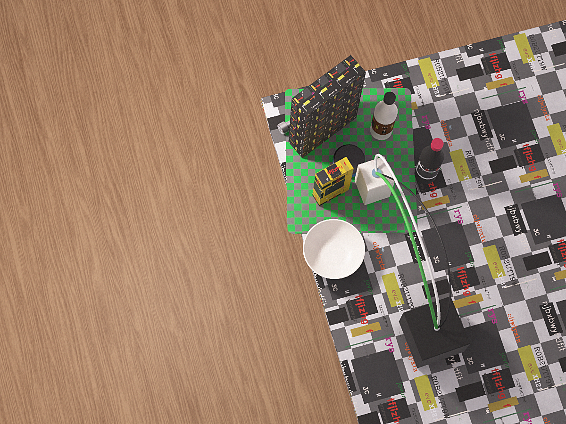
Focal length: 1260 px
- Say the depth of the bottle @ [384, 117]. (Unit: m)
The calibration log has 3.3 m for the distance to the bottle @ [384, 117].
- 3.3 m
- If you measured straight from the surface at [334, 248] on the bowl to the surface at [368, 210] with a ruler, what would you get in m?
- 0.14 m
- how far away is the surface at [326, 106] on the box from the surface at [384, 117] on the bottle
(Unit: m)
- 0.2 m
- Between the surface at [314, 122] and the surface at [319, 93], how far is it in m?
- 0.11 m
